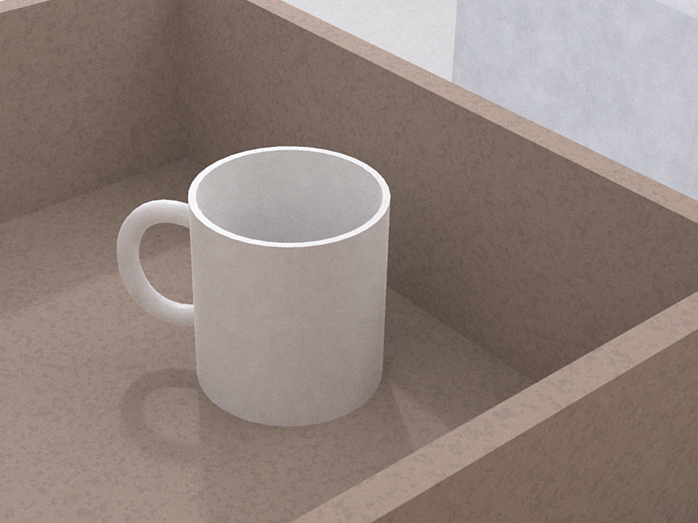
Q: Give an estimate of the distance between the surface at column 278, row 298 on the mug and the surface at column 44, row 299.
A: The distance is about 166 millimetres.
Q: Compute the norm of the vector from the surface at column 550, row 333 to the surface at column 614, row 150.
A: roughly 1610 millimetres
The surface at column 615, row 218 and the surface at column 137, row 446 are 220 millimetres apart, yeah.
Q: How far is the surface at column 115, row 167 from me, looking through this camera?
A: Depth: 743 millimetres.
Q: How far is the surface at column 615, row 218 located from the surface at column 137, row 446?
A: It's 220 millimetres.
